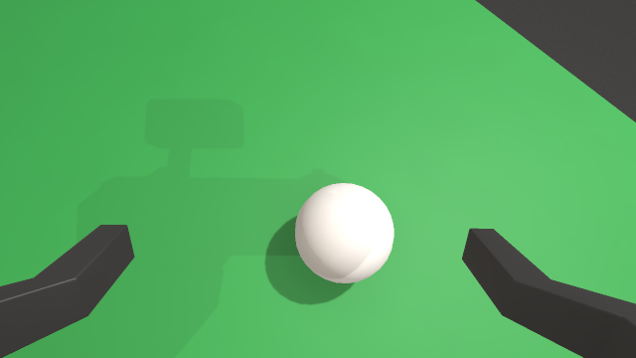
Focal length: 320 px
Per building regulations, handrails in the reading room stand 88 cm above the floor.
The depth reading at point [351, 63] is 33 cm.
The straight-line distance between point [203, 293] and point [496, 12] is 178 cm.
